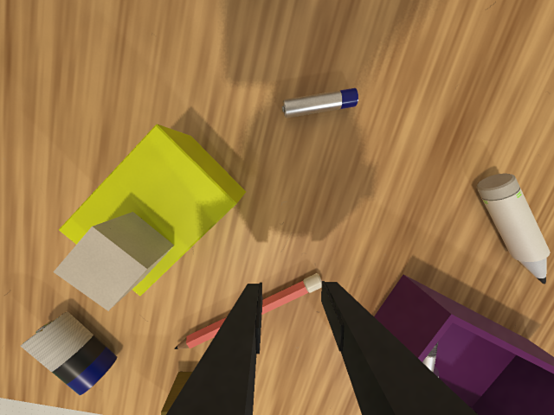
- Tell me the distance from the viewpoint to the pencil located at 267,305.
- 15.6 centimetres
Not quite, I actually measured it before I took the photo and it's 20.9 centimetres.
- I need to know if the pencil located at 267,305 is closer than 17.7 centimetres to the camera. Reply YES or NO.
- NO
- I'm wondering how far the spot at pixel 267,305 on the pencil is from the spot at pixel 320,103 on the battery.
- 18.4 centimetres
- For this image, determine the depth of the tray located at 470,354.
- 23.9 centimetres
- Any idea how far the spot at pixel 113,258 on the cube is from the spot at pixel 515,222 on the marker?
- 29.8 centimetres
